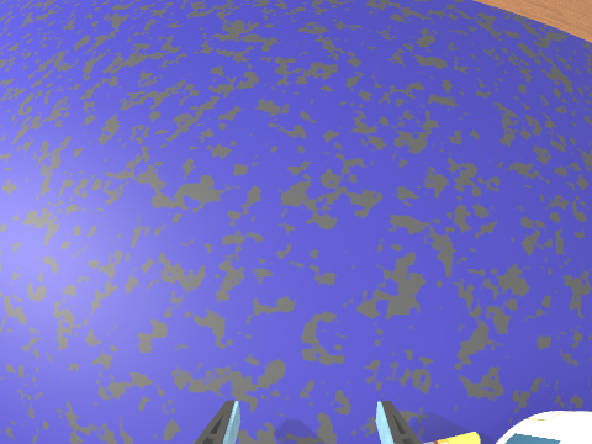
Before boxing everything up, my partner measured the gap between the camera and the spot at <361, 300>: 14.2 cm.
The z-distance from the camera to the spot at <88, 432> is 12.4 cm.
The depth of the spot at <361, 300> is 14.2 cm.
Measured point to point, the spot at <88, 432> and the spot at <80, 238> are 8.6 cm apart.
